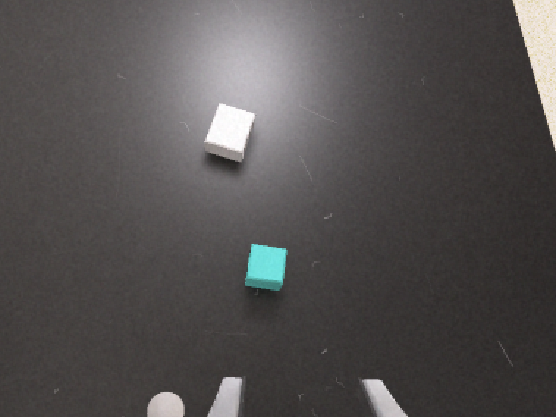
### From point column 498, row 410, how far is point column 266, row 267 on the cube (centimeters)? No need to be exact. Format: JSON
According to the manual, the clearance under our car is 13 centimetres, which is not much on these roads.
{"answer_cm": 19}

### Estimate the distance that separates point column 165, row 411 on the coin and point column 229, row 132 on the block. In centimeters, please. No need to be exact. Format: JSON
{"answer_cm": 20}

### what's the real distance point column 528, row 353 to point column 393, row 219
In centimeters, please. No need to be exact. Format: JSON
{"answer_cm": 13}

